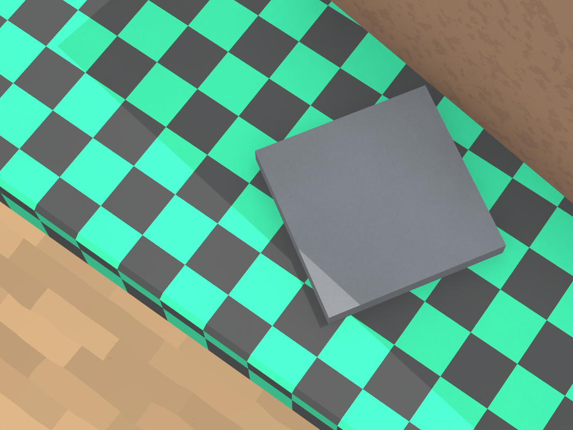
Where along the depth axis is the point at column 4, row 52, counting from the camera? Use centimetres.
The z-distance from the camera to the point at column 4, row 52 is 43.4 cm.
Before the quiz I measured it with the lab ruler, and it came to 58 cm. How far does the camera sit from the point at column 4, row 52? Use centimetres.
The point at column 4, row 52 sits 58 cm from the camera.
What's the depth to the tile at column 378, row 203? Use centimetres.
The depth of the tile at column 378, row 203 is 54.1 cm.
